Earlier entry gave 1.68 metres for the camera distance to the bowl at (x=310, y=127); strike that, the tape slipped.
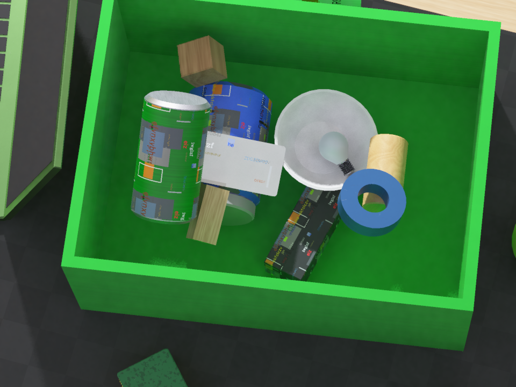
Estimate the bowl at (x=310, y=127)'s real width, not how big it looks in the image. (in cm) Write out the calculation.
Distance from the camera ≈ 223.3 cm
Edge pixels: (277, 123), (367, 153)
Size in the image = √((367 − 277)² + (153 − 123)²) = 95 px
Focal length ≈ 2160 px
True size = distance from the camera × size in the image / focal length = 223.3 × 95 / 2160 = 9.8 cm
